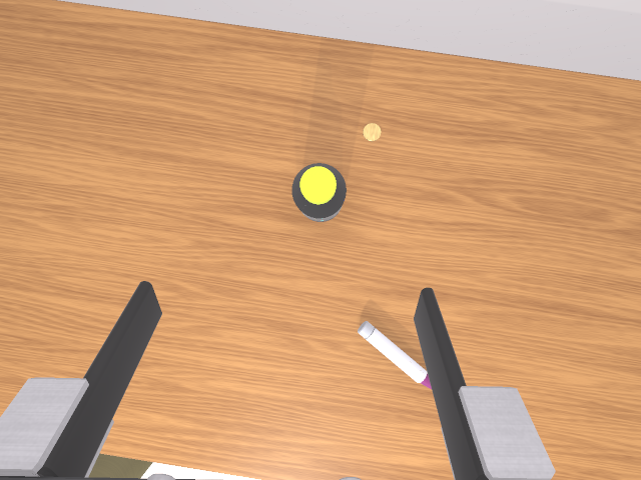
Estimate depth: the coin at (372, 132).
39.7 centimetres

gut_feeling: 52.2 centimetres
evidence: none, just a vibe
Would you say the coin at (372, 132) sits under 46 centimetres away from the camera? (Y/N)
Y

